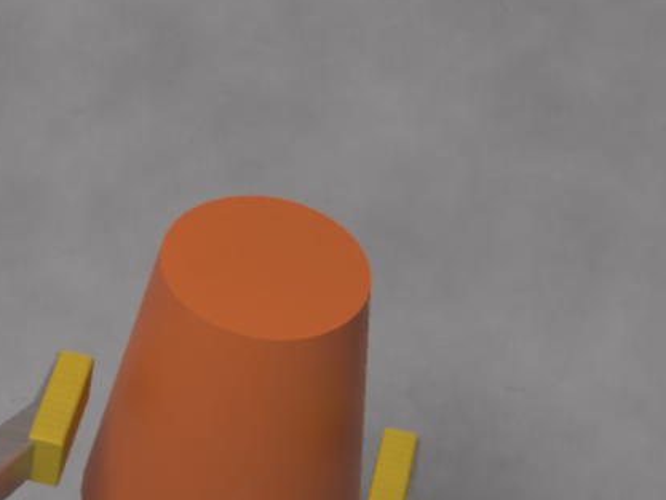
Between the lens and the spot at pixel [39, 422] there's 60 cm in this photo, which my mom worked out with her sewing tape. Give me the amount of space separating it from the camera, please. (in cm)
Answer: 60
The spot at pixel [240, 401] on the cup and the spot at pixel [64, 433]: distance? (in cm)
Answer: 4.1
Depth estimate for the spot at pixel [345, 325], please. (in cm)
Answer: 59.4
